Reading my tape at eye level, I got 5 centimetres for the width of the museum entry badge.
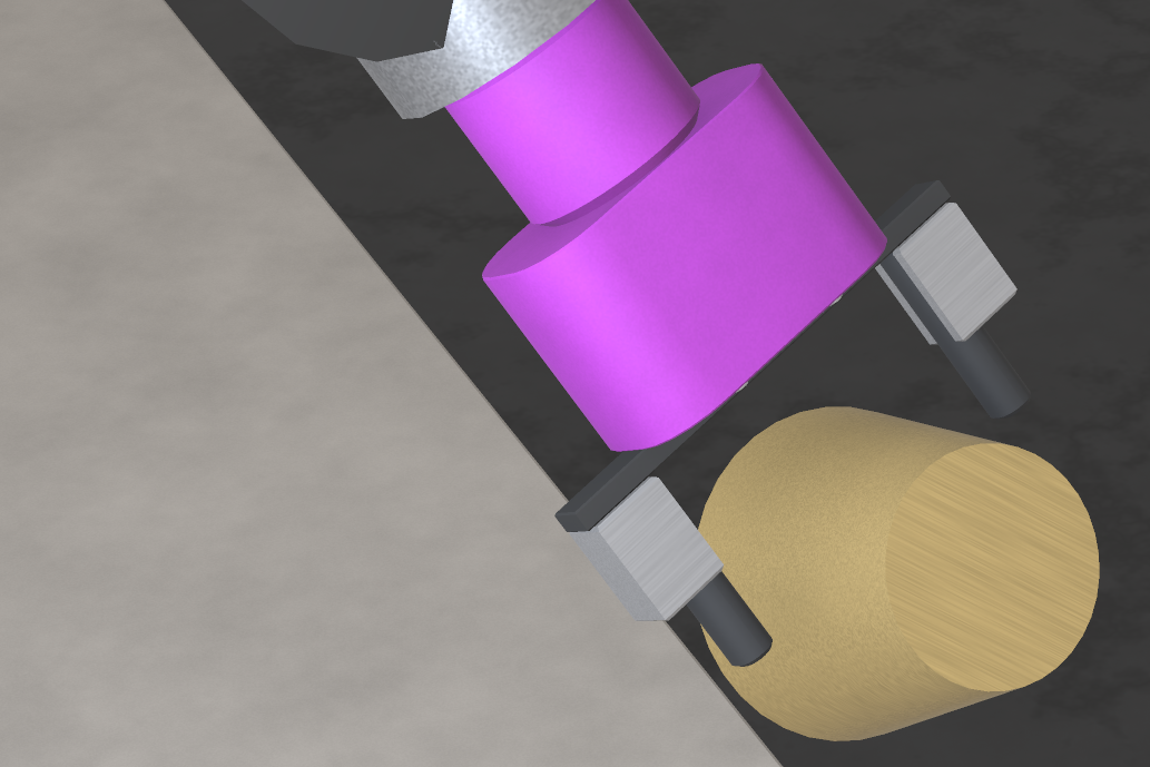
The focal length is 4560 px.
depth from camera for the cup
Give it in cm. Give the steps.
Actual span ≈ 9.4 cm
Edges: (728, 577), (1098, 565)
Span in pixels = √((1098 − 728)² + (577 − 565)²) = 370 px
Distance = focal length × actual span / span in pixels = 4560 × 9.4 / 370 = 115.8 cm
